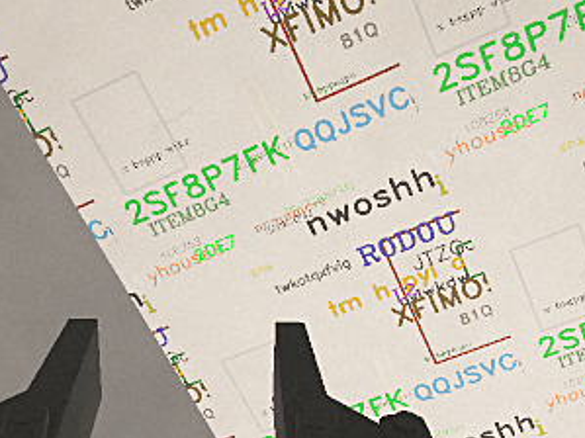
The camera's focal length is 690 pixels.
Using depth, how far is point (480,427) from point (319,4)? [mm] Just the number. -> 198
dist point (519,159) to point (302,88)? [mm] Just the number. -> 86
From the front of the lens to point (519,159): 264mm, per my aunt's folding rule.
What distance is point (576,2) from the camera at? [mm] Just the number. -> 240
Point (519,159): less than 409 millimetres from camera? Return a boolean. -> true
